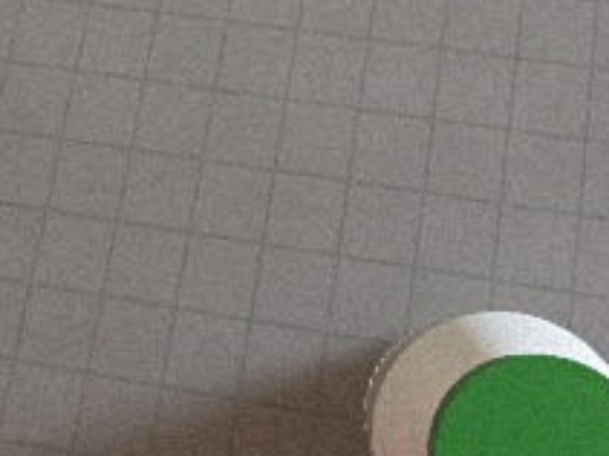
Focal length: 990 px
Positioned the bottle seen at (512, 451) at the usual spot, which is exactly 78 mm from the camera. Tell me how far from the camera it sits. 78 mm
